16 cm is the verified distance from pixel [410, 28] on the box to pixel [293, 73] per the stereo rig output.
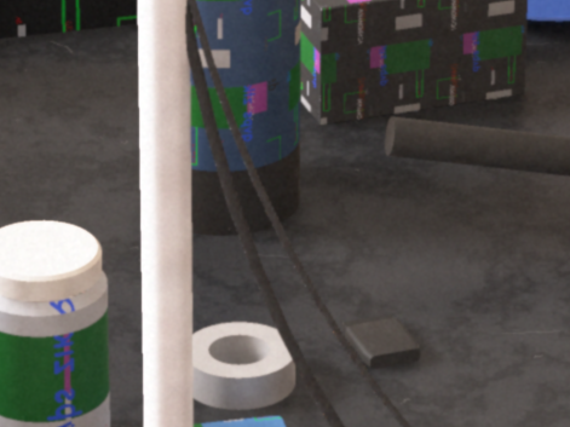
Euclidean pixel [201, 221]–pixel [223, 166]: 65 cm
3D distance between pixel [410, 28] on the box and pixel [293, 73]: 16 cm
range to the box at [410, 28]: 272 cm
